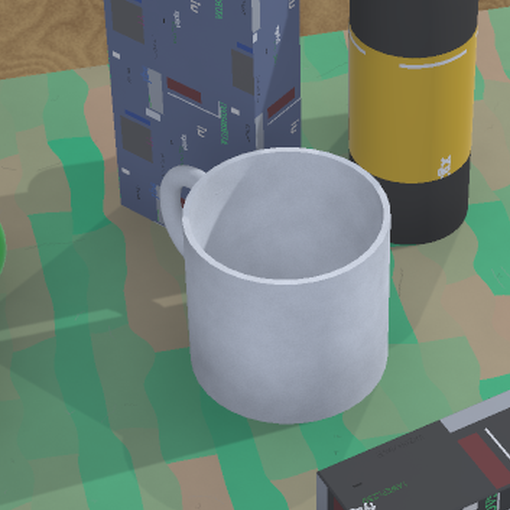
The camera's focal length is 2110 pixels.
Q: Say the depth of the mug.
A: 0.909 meters.
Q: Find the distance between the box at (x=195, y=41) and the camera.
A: 0.958 meters.
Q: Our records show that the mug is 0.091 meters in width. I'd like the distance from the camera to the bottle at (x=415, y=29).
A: 0.965 meters.
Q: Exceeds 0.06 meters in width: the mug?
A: Yes.
